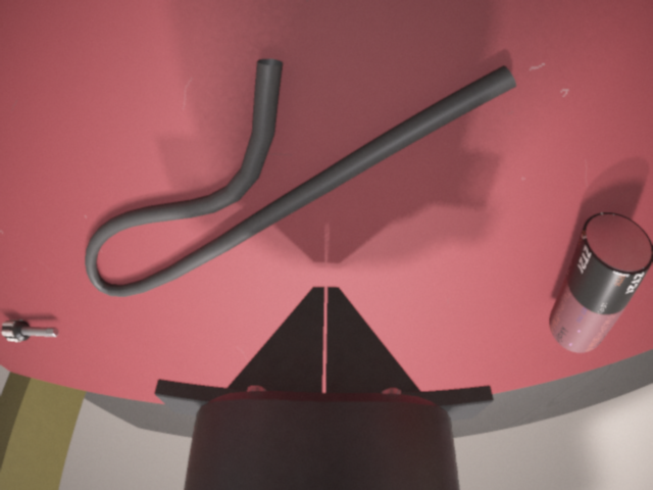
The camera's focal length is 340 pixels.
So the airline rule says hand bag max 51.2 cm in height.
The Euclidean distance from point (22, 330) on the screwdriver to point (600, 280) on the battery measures 37.8 cm.
